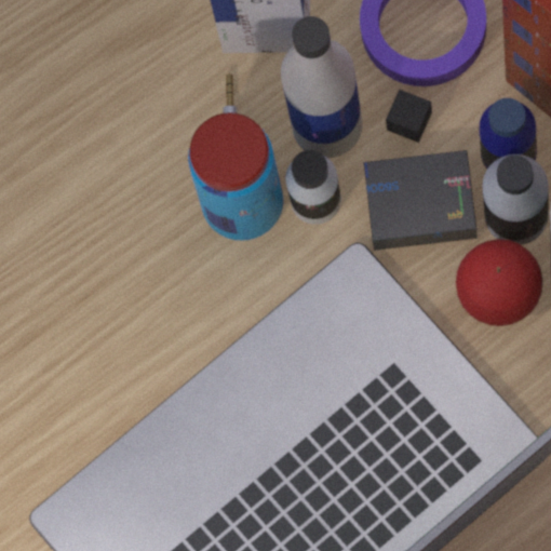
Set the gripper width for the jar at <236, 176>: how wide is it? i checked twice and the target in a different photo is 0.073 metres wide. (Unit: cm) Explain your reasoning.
Depth ≈ 317.7 cm
Edges: (195, 186), (276, 166)
Apparent span = sqrt((276 - 195)^2 + (186 - 166)^2) = 83 px
Focal length ≈ 3930 px
Real span = depth * apparent span / focal length = 317.7 * 83 / 3930 = 6.7 cm
